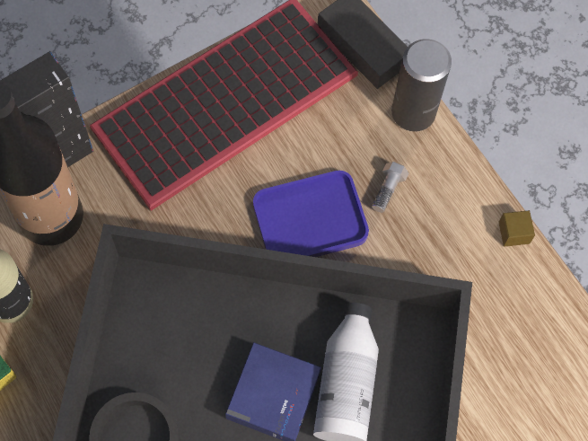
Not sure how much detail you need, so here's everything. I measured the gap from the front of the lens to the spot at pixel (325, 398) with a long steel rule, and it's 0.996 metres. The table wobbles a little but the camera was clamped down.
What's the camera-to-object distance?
According to the information above, 0.996 metres.

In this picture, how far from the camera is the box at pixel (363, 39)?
That's 1.136 metres.

